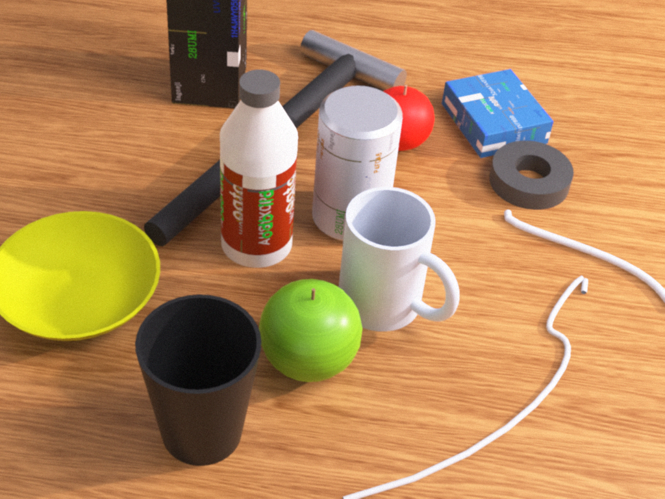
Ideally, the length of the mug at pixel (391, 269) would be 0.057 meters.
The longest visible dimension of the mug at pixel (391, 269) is 0.11 meters.
